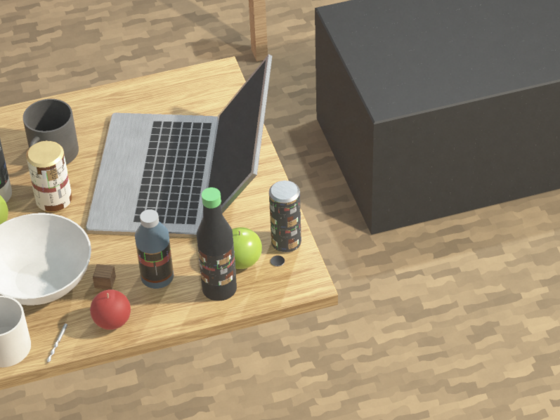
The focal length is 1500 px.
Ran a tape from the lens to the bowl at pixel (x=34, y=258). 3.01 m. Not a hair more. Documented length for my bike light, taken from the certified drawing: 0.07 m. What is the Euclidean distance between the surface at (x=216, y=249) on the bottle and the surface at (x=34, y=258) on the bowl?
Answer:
0.42 m
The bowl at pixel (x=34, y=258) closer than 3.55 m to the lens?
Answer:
yes
